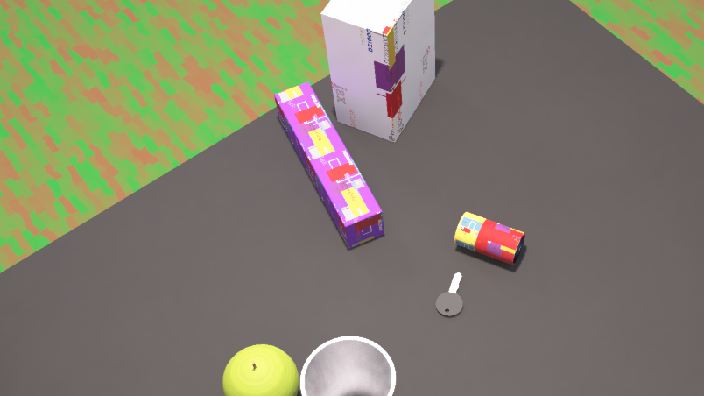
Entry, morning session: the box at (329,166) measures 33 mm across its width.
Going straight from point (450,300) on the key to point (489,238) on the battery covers 51 mm.
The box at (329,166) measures 33 mm across.
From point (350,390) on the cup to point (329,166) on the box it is 171 mm.
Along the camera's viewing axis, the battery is 648 mm out.
